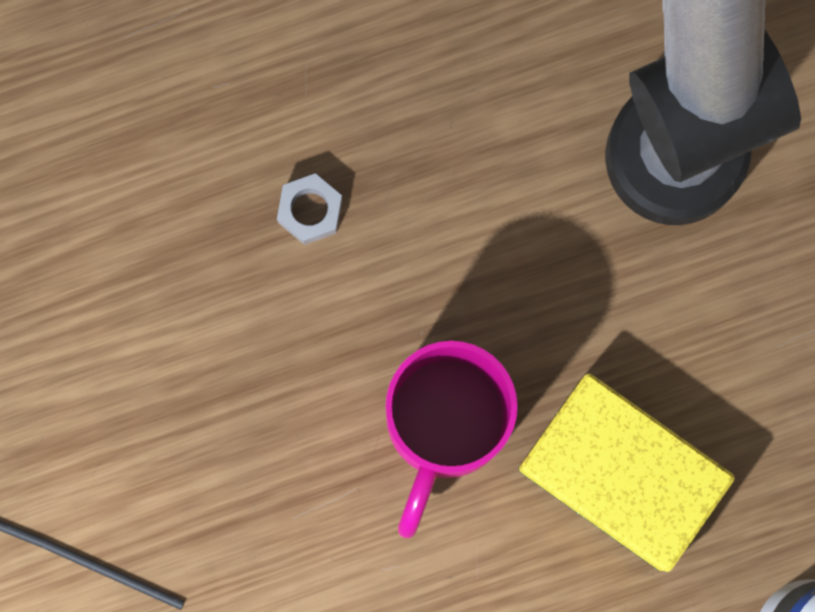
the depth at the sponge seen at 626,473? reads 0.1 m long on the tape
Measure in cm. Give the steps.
Physical span = 10.0 cm (your figure)
Edge pixels: (552, 420), (701, 526)
Span in pixels = √((701 - 552)² + (526 - 420)²) = 183 px
Focal length ≈ 2320 px
Depth = focal length × physical span / span in pixels = 2320 × 10.0 / 183 = 126.8 cm
